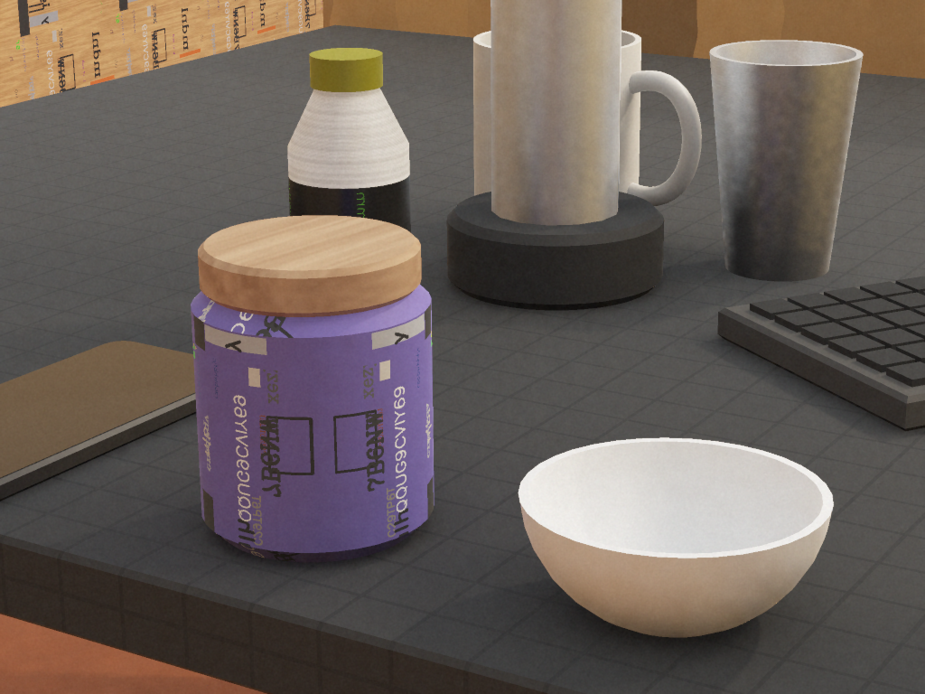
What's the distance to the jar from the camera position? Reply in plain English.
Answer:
The camera sees the jar at a depth of 615mm.
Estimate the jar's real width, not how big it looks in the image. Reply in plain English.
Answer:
The width of the jar is 76mm.
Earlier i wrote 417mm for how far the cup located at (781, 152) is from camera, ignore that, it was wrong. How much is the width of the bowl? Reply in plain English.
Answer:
The span of the bowl from edge to edge is 85mm.
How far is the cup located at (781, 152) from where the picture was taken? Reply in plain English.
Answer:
The cup located at (781, 152) has a depth from the camera of 913mm.
